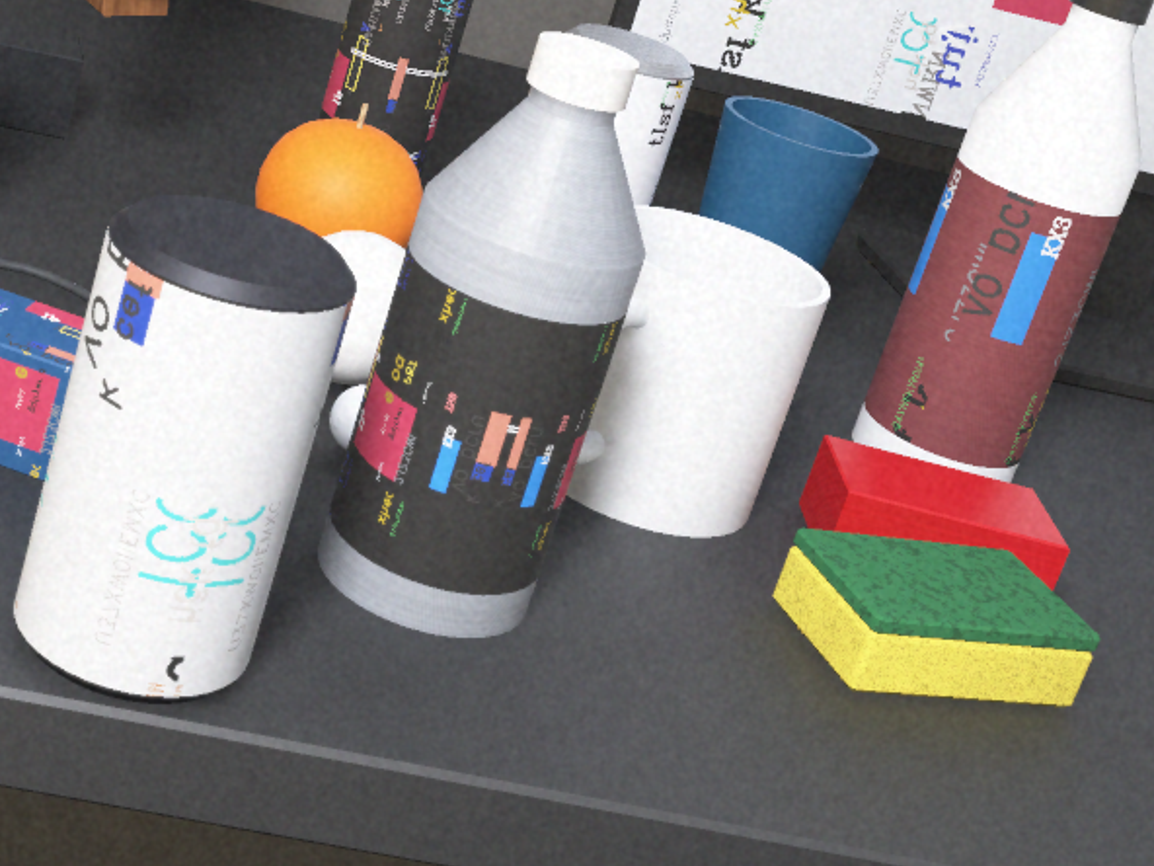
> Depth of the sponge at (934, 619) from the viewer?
27.6 inches.
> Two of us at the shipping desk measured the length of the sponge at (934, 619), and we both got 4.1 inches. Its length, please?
4.1 inches.
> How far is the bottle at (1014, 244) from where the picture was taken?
33.8 inches.
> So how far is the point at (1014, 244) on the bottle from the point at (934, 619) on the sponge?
8.1 inches.
